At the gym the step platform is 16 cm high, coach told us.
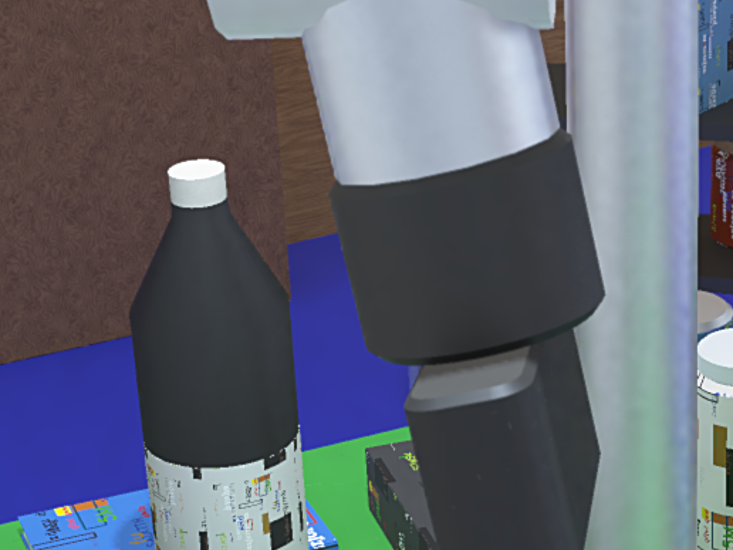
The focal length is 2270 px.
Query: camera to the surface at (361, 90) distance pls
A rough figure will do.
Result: Close to 55 cm.
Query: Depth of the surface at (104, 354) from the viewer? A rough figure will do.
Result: Around 381 cm.
